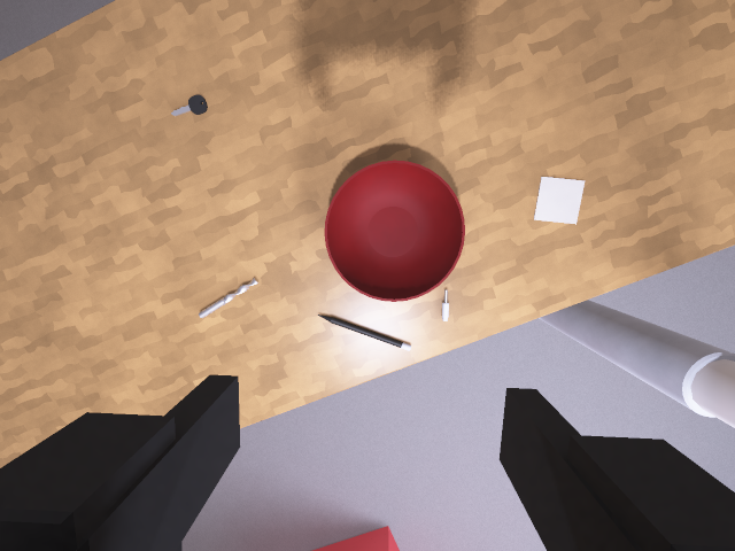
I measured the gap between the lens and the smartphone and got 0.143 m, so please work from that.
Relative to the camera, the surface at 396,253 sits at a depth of 0.432 m.
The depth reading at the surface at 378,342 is 0.456 m.
